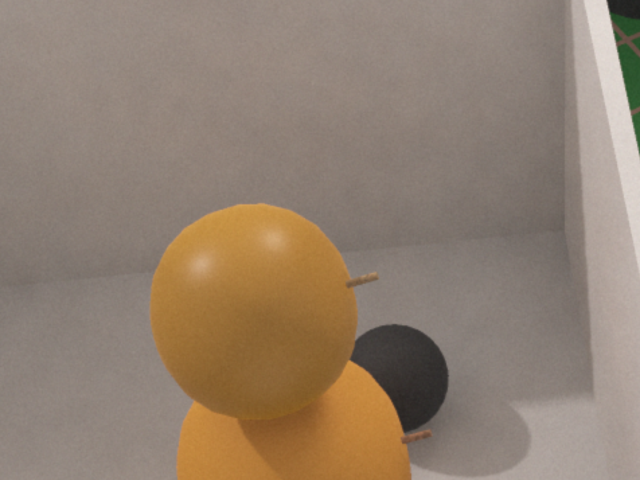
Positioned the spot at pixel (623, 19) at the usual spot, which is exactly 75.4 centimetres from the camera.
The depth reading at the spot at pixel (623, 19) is 75.4 centimetres.
